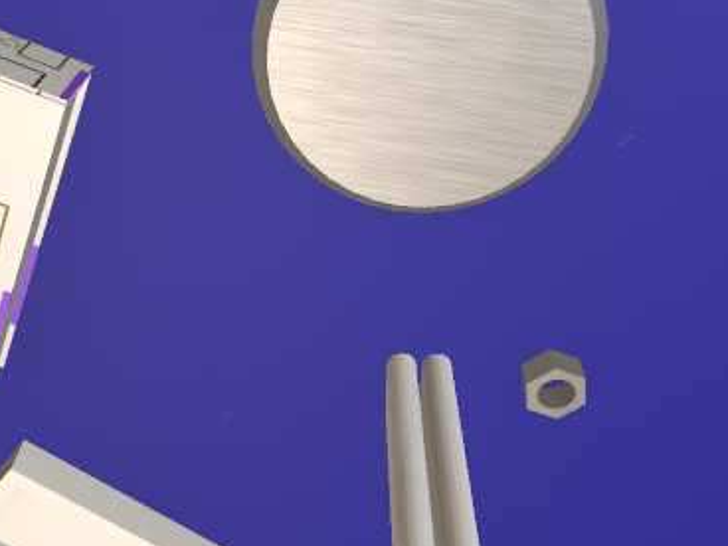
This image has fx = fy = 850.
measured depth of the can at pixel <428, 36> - 19.5cm
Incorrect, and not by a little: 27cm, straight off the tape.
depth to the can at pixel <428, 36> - 27cm
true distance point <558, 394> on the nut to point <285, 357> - 13cm
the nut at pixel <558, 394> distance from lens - 41.3cm
